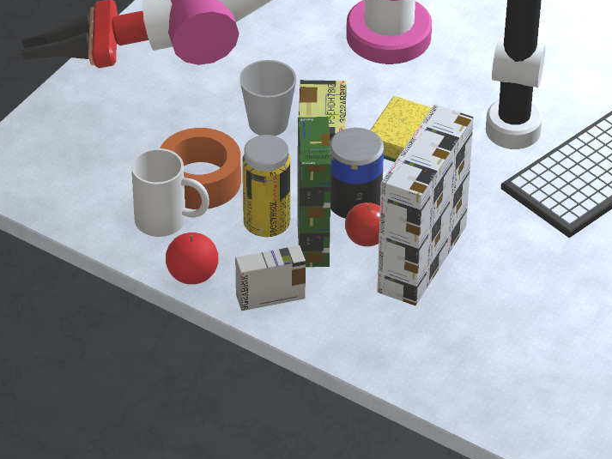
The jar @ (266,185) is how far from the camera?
Around 348 cm.
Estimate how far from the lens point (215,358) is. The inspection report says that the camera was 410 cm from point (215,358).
410 cm.
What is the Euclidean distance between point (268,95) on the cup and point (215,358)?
Around 76 cm.
